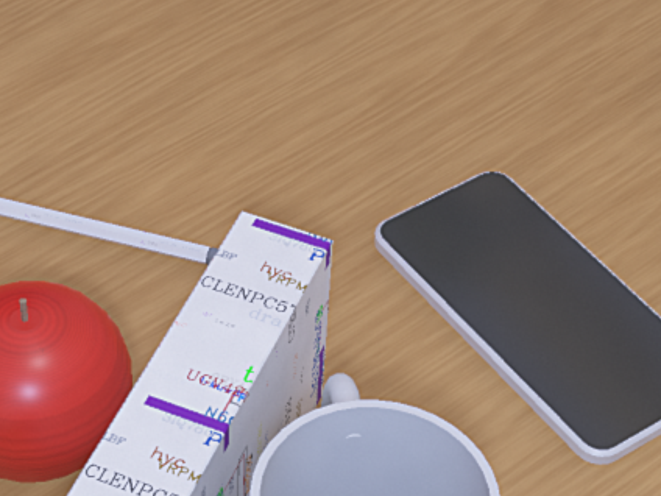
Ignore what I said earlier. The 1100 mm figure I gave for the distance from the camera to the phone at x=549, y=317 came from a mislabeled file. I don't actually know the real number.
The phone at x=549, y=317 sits 794 mm from the camera.
